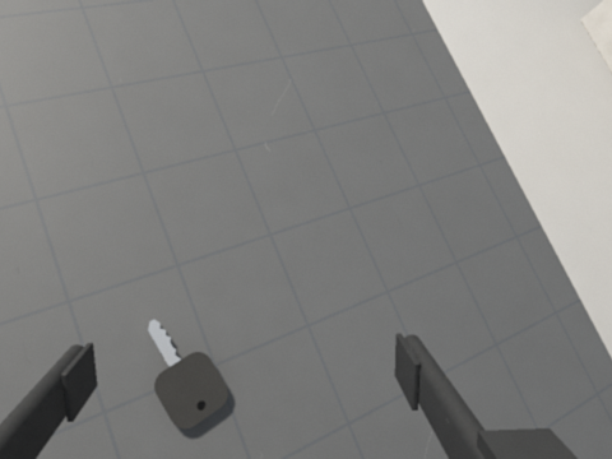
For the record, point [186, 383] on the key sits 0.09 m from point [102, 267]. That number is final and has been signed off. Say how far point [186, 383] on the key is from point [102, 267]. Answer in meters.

0.09m

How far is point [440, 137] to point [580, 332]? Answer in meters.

0.2m

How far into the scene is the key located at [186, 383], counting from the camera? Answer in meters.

0.296m

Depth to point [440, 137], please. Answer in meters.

0.434m

